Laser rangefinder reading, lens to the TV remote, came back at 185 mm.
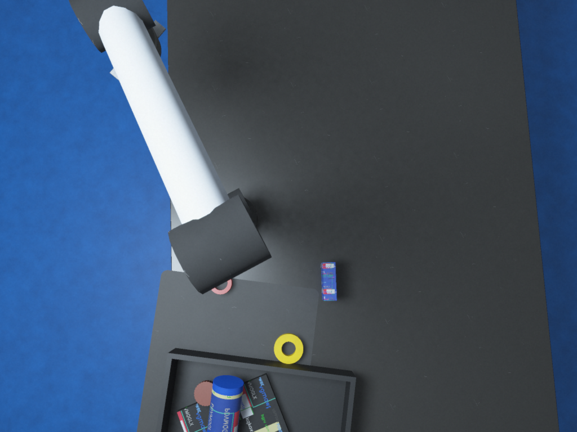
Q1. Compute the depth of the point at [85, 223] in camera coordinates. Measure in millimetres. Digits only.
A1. 2035

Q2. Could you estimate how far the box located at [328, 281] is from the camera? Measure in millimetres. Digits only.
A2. 1097

